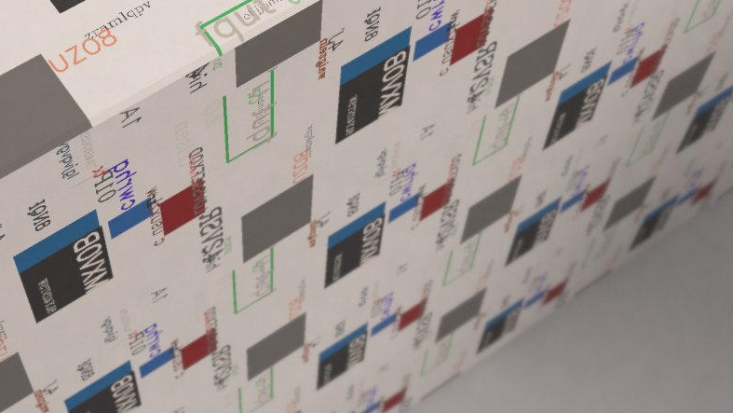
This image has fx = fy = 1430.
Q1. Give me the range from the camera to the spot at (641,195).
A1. The spot at (641,195) sits about 36.1 centimetres away.

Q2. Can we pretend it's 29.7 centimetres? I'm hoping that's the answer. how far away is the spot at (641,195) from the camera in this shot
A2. 36.1 centimetres from the camera.

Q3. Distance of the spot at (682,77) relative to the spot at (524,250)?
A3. I get 5.5 centimetres.

